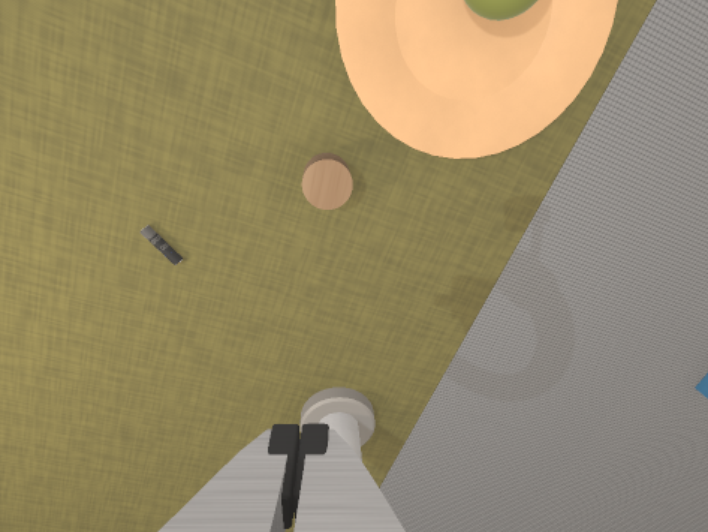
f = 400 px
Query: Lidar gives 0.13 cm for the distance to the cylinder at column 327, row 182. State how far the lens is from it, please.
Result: I think there's been a mix-up: it looks like 34.3 cm, not 0.13 cm.
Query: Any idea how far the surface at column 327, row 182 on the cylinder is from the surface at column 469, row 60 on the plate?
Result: It comes to 15.8 cm.
